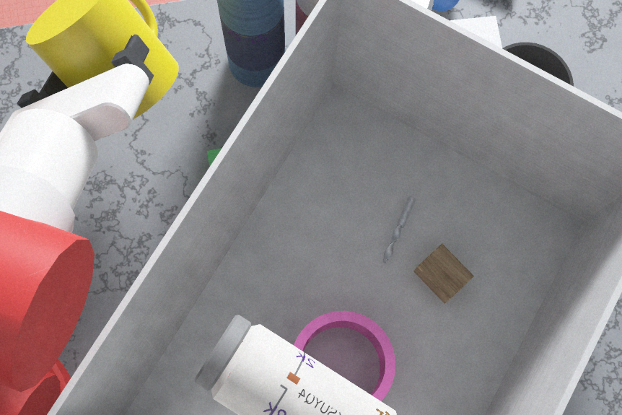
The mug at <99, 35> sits 0.641 m from the camera.
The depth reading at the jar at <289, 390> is 0.592 m.
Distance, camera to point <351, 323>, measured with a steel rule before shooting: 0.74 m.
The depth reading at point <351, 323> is 0.74 m.
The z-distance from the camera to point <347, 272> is 0.789 m.
